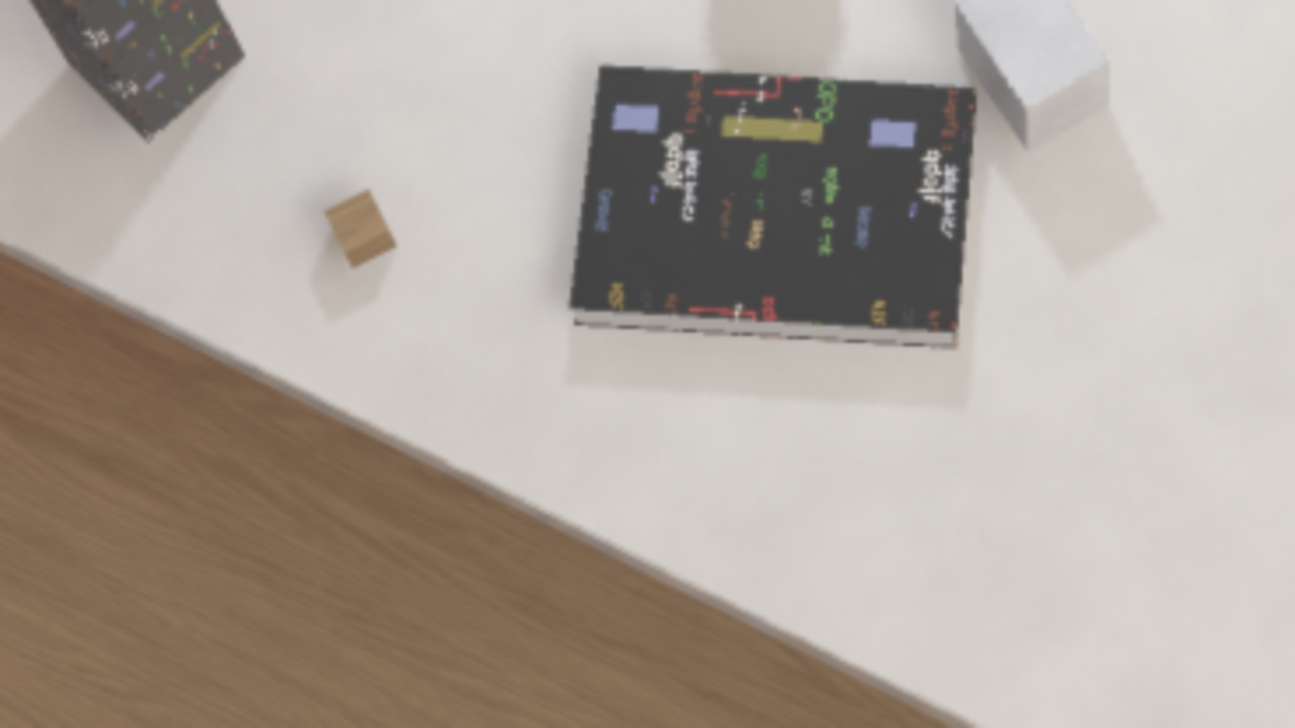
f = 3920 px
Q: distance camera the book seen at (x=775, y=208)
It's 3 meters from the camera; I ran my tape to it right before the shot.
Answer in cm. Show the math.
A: Depth: about 300.0 cm, as given
So the depth is 300.0 cm.
